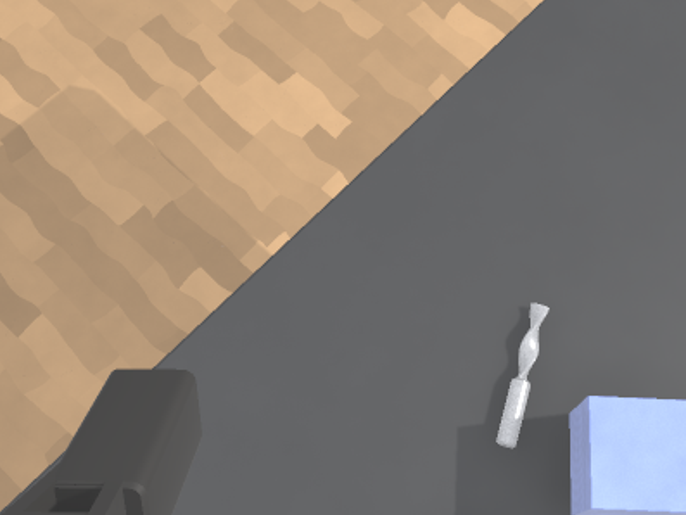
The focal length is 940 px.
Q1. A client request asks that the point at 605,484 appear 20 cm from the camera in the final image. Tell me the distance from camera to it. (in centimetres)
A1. about 42.6 cm

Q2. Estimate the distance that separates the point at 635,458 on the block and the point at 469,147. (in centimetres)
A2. about 20.1 cm

